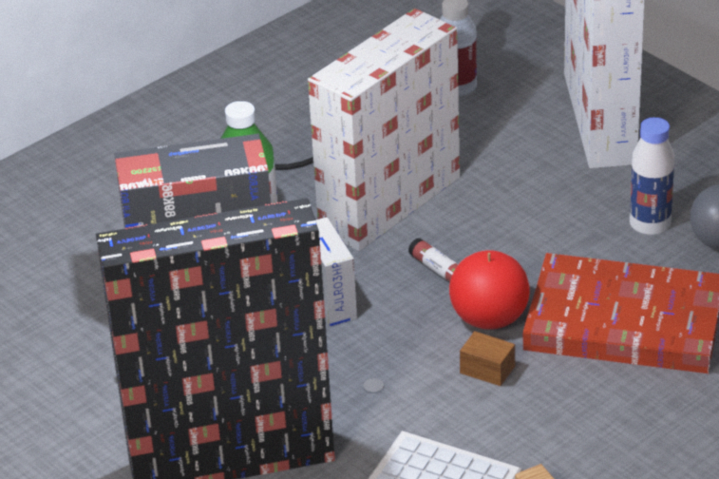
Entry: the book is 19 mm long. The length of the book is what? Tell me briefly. About 19 centimeters, going by the photo. Is 19 mm a typo?
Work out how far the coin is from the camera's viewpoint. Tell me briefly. About 243 centimeters from the camera.
